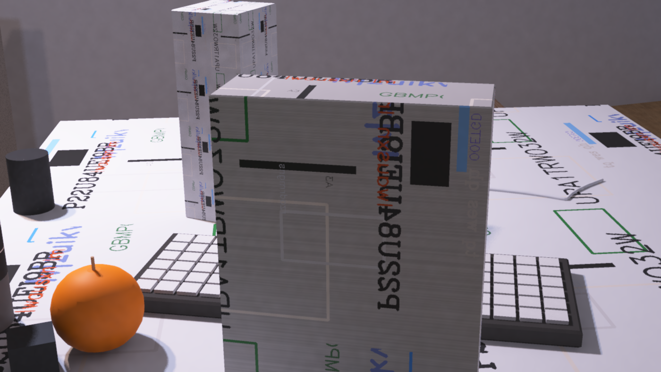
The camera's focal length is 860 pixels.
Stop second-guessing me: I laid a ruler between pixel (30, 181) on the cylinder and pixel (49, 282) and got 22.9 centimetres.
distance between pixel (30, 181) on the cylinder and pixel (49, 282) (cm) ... 22.9
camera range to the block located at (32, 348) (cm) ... 76.8
